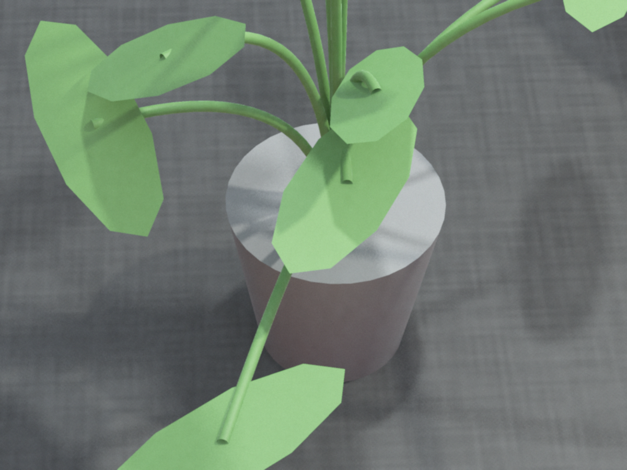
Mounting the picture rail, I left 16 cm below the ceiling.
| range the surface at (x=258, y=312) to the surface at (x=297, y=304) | 3.7 cm |
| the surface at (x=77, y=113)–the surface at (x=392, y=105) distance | 11.5 cm |
